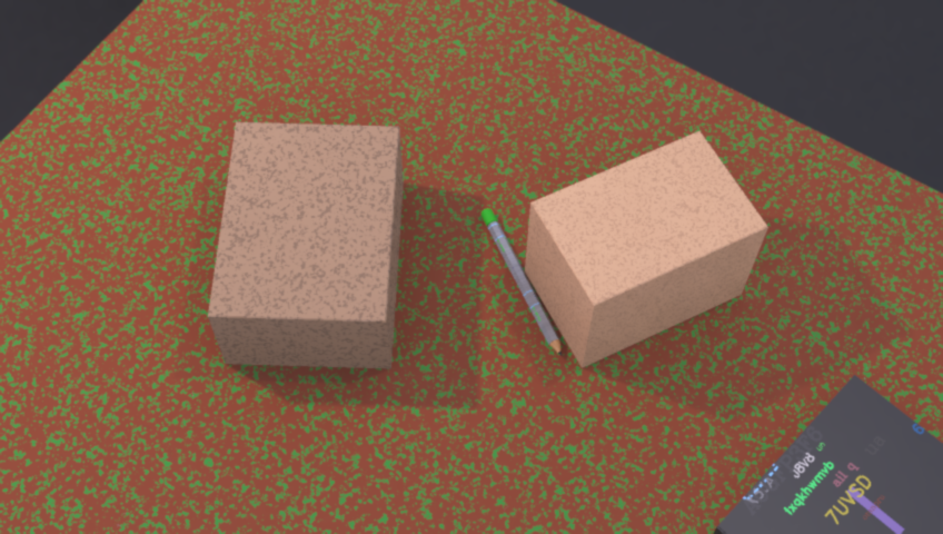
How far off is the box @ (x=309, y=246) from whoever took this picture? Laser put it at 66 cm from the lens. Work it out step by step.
Distance = 66.0 cm (your figure)
So the depth is 66.0 cm.
